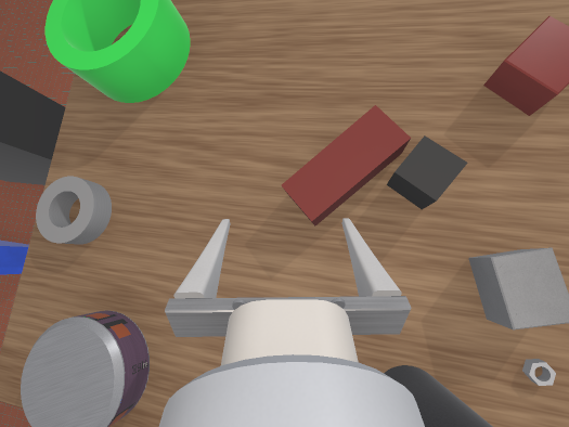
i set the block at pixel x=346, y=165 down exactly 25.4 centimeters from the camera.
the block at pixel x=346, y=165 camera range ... 25.4 centimeters
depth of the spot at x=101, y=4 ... 34.8 centimeters
